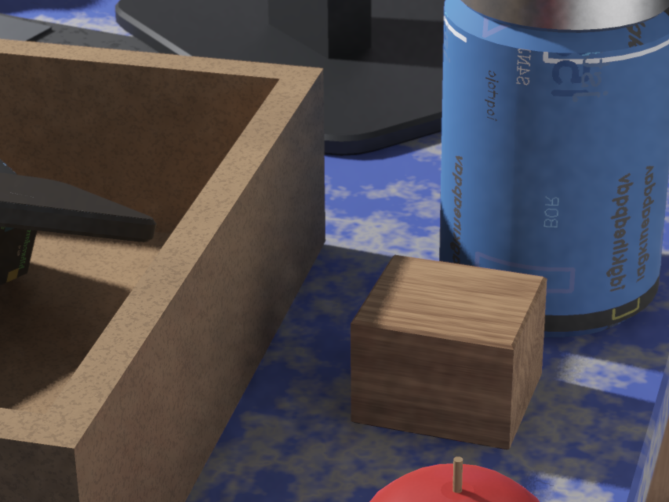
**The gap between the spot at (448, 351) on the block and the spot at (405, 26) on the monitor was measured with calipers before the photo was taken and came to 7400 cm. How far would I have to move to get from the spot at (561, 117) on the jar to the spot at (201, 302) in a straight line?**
14.2 cm.

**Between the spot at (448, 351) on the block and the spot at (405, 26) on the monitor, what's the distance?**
7400 cm can't be right. It looks like about 35.1 cm.

